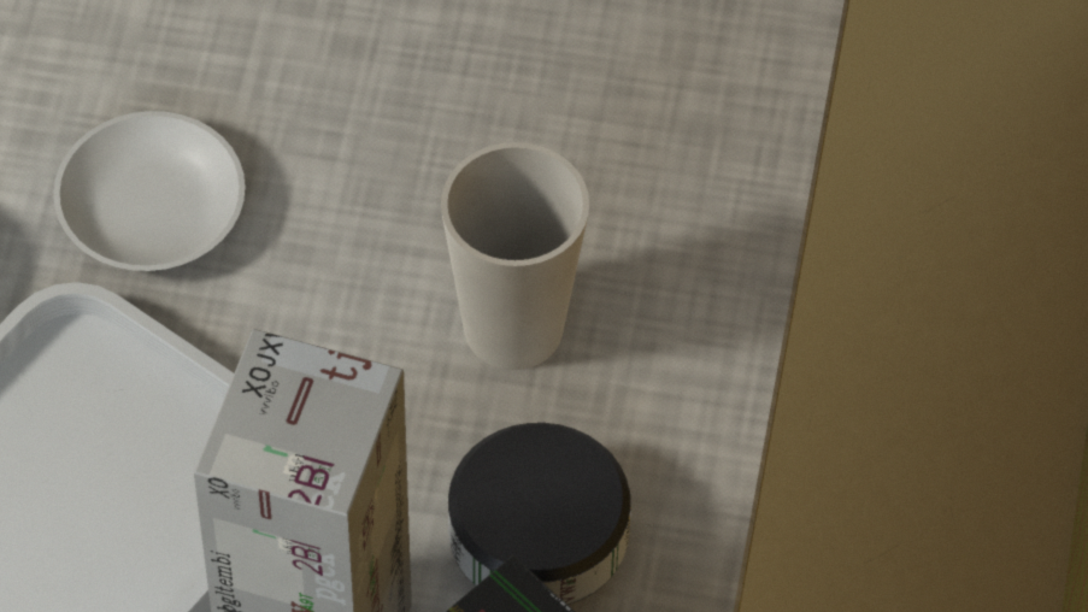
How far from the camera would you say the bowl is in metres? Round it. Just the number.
2
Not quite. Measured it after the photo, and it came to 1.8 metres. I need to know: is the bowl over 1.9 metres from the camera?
Nope
